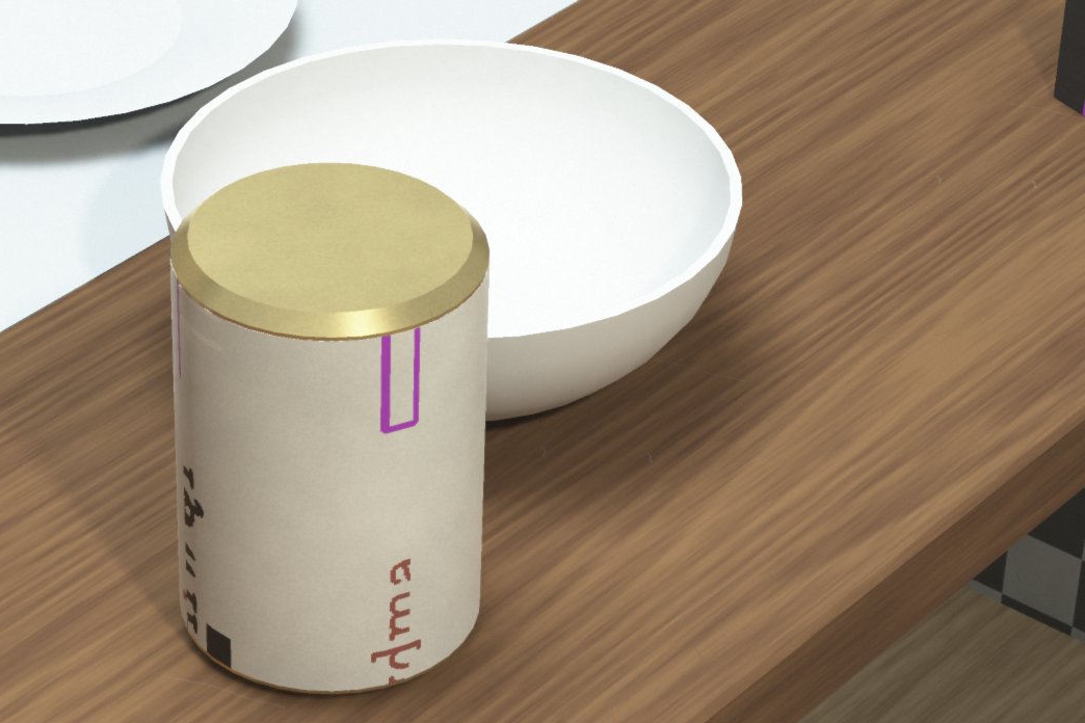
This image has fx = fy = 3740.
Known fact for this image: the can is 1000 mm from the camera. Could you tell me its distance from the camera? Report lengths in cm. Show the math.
Depth ≈ 100.0 cm (as stated)
So the depth is 100.0 cm.
